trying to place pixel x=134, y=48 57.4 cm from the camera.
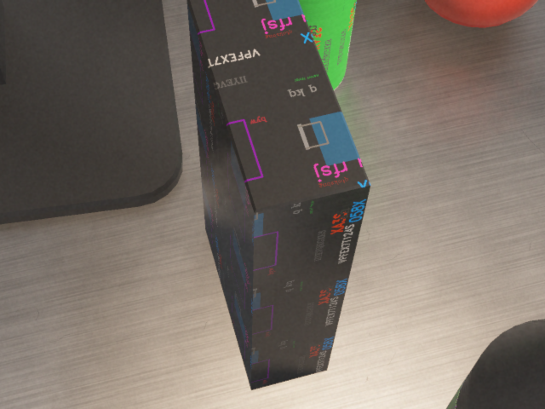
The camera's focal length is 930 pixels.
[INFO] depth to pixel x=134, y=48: 51.8 cm
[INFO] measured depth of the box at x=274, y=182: 28.6 cm
